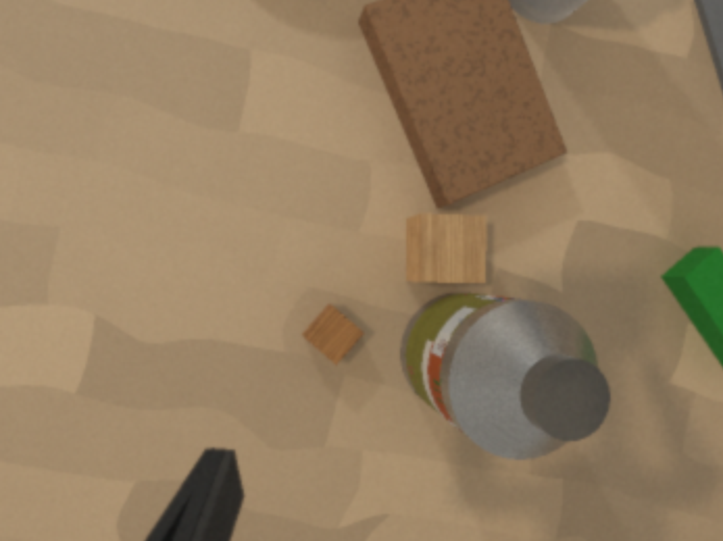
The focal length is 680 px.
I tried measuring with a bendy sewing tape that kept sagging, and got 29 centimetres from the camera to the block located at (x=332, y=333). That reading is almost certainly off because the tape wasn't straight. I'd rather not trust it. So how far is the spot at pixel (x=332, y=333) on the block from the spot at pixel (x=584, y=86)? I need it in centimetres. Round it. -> 20 centimetres.
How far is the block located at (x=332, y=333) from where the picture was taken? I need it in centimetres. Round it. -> 34 centimetres.
